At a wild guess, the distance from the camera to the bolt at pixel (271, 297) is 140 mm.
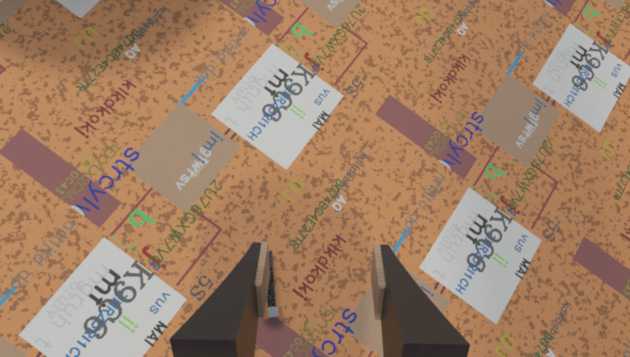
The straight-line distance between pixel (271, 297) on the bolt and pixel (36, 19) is 212 mm.
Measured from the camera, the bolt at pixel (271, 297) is 275 mm away.
